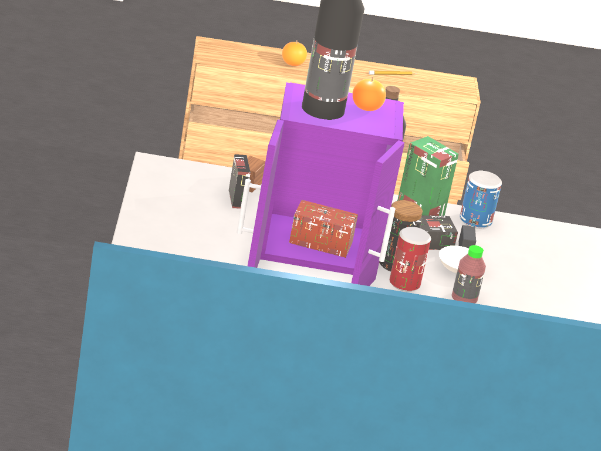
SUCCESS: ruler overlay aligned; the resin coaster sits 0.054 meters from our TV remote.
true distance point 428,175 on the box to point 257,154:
1.28 meters
